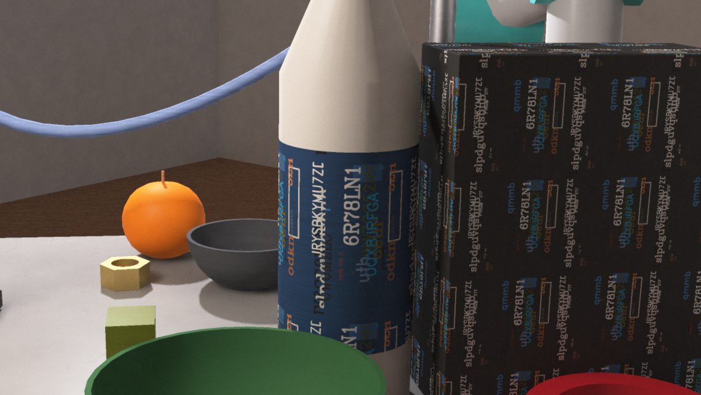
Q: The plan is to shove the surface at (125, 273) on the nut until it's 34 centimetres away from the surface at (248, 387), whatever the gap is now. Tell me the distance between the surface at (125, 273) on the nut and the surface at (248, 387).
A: about 24.3 centimetres
